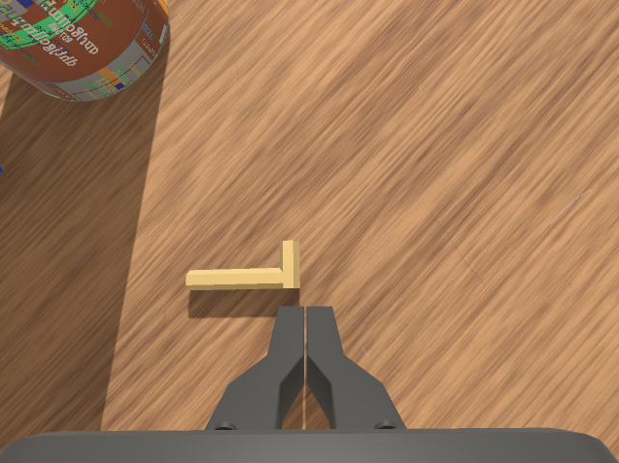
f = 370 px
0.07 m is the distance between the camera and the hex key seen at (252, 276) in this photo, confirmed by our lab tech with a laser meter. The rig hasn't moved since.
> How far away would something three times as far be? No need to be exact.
0.21 m
